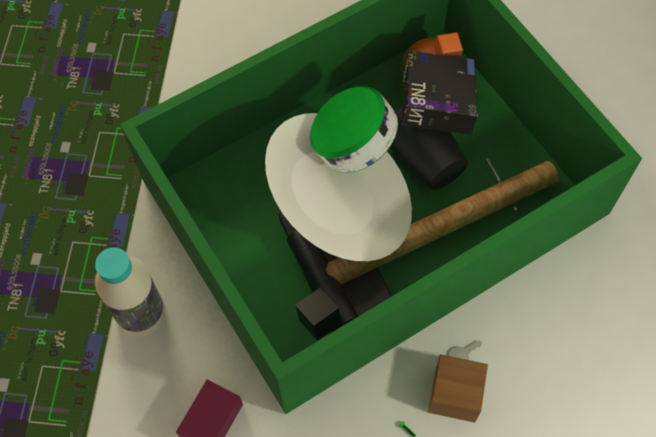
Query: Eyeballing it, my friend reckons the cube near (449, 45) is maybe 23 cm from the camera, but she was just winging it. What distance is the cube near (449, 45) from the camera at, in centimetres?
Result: About 97.3 cm.
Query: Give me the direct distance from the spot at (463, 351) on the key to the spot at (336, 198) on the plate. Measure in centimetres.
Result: About 19.6 cm.
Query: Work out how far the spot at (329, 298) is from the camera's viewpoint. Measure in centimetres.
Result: About 87.5 cm.
